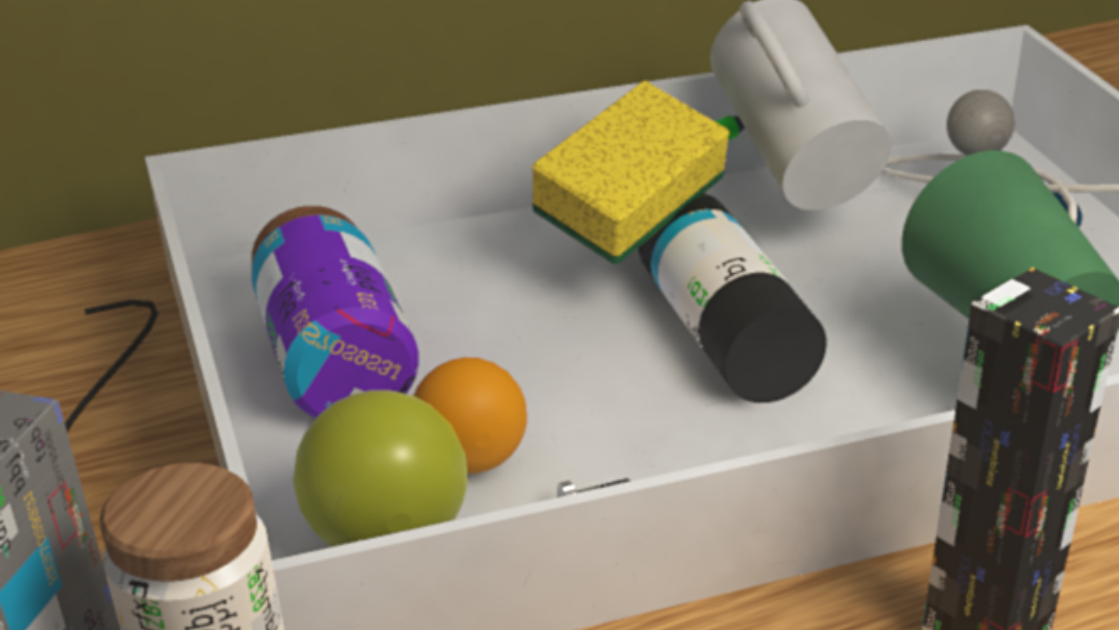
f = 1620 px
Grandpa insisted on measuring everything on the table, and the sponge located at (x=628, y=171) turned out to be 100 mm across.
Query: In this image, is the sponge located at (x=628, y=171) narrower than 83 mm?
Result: Nope.
